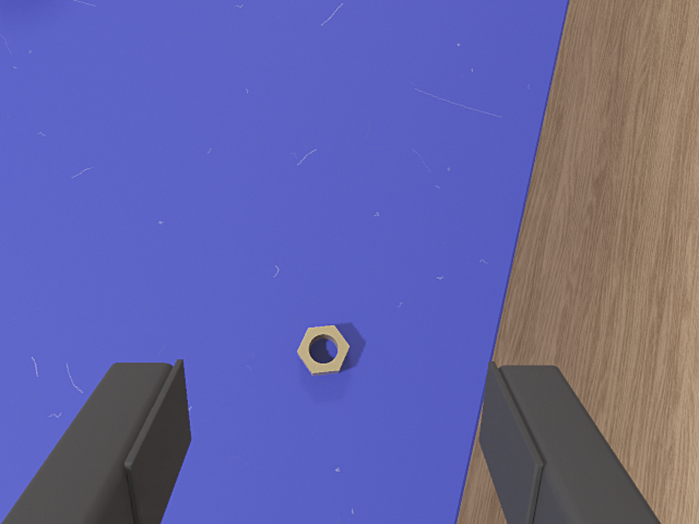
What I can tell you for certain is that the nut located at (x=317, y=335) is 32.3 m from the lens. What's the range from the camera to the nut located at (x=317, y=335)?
About 32.3 centimeters, going by the photo. Is 32.3 m a typo?

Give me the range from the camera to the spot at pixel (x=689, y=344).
The spot at pixel (x=689, y=344) sits about 109 centimeters away.

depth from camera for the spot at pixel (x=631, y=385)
That's 106.2 centimeters.

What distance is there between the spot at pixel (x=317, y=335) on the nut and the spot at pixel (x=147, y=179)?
I get 15.1 centimeters.

